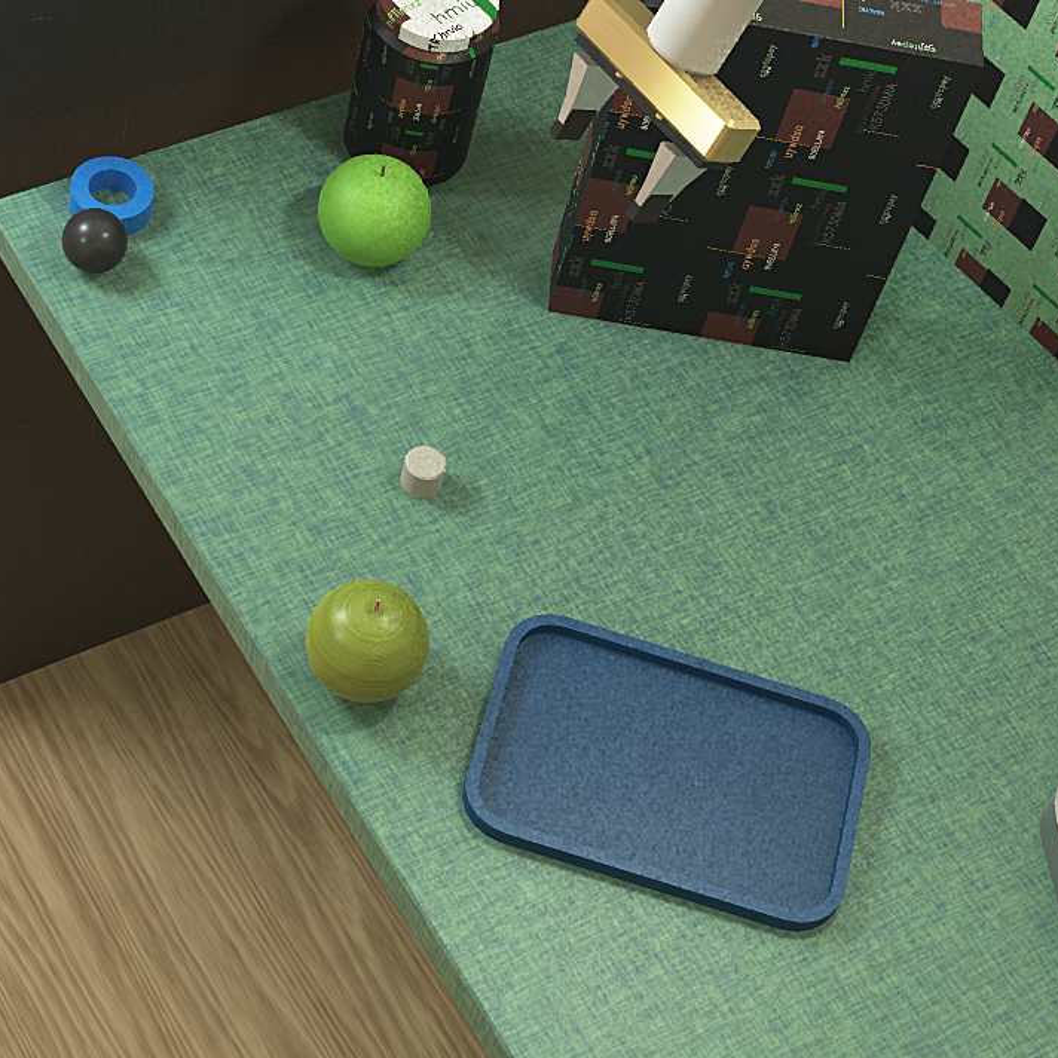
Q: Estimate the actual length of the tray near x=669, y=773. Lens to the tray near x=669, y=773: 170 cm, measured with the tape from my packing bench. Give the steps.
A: Depth = 170.0 cm (given)
Opposite edges: (484, 714), (856, 829)
Apparent size = sqrt((856 - 484)**2 + (829 - 714)**2) = 389 px
Focal length ~ 2790 px
Actual size = depth * apparent size / focal length = 170.0 * 389 / 2790 = 23.7 cm
